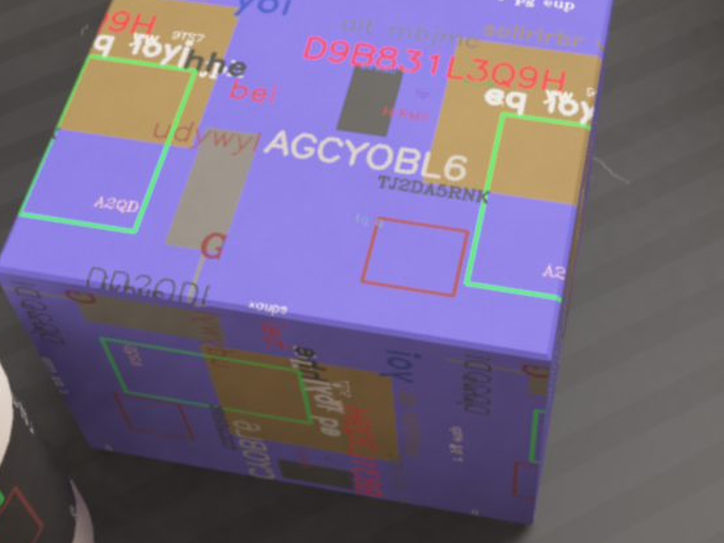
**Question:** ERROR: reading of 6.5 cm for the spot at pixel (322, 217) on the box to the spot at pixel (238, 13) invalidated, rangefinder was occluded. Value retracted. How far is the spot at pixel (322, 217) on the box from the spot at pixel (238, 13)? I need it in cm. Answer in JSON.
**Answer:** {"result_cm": 5.3}

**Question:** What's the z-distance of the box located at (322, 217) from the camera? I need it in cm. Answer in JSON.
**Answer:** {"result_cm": 24.1}

